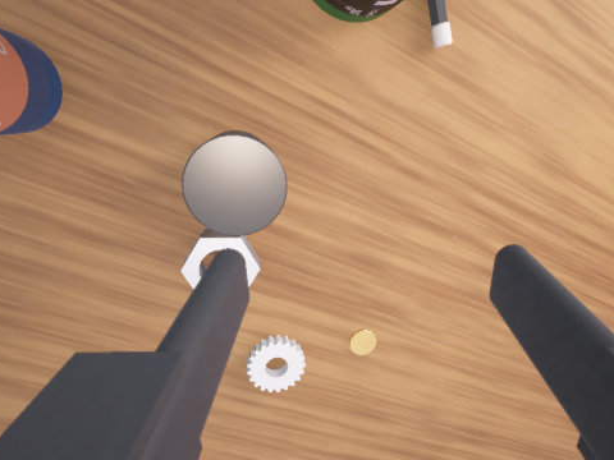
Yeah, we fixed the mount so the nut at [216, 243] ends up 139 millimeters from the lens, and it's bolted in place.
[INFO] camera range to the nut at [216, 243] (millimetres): 139
